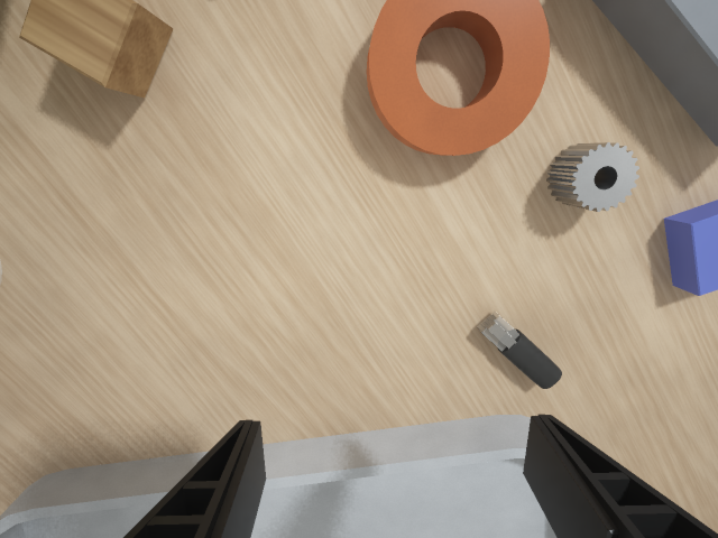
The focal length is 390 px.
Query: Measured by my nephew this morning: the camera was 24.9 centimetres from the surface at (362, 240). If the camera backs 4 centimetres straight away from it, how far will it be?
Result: 28.9 centimetres
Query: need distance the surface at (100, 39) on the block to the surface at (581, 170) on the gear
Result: 24.6 centimetres
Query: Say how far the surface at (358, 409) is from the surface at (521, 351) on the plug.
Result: 12.1 centimetres
